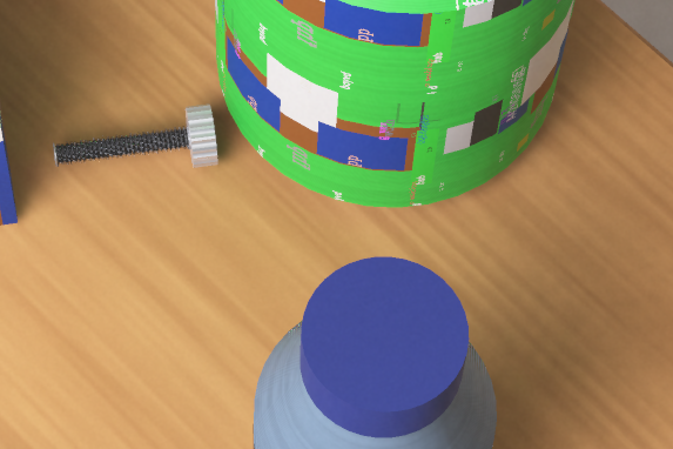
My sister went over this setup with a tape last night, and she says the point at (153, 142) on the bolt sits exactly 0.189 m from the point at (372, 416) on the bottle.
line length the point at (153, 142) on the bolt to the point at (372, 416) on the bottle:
0.189 m
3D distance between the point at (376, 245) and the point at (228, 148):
0.049 m
